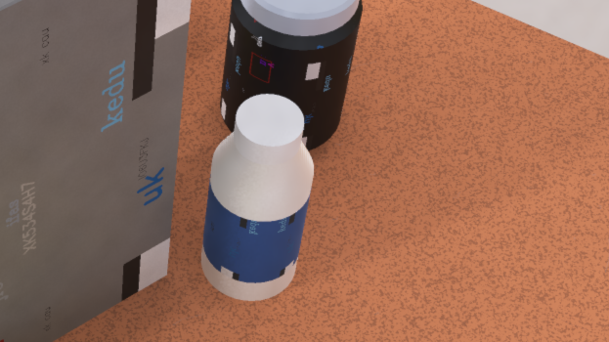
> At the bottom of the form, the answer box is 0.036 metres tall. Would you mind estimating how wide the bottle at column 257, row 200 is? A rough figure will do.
0.05 metres
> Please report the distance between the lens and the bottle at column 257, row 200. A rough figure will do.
0.77 metres
